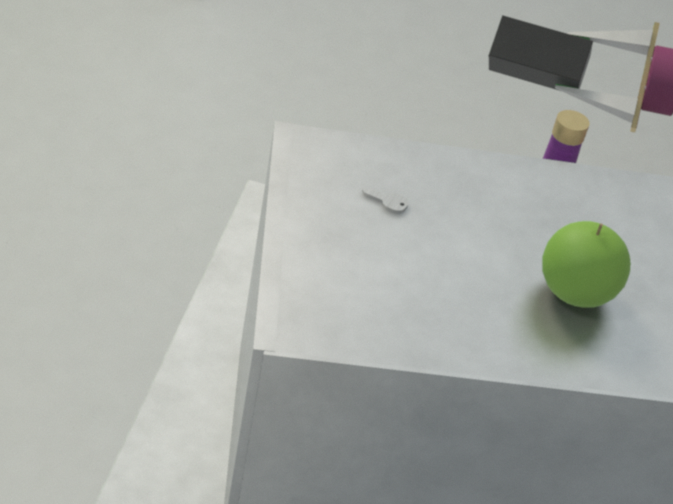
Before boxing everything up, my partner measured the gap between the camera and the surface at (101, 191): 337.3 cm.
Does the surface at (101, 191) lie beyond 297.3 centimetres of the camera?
yes
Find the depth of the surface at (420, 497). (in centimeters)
131.1
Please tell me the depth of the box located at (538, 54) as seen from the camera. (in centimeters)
181.7
